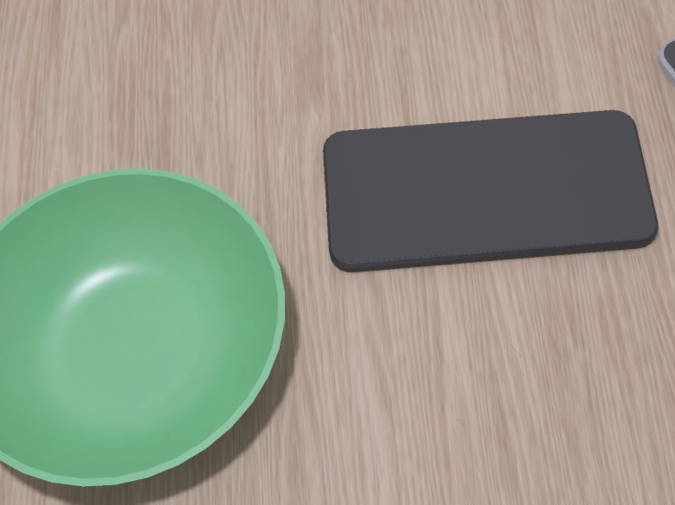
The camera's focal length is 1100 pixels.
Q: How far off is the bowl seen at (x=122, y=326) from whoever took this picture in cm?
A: approximately 50 cm
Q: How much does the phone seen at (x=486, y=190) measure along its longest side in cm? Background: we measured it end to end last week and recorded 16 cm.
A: 16 cm
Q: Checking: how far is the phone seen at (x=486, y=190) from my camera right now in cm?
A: approximately 54.3 cm
